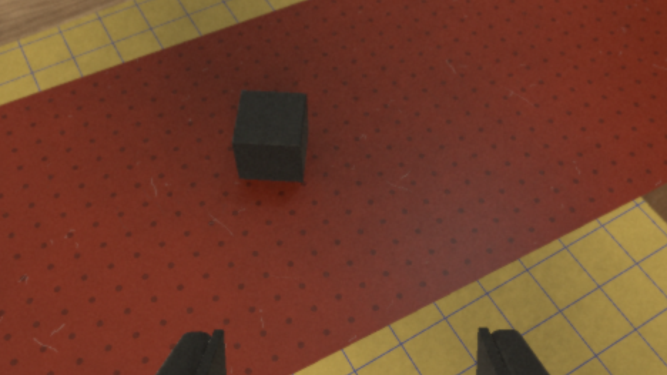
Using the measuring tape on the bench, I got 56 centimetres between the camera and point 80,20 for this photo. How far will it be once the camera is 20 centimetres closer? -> 36 centimetres
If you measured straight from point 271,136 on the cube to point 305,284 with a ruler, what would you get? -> 9.8 centimetres
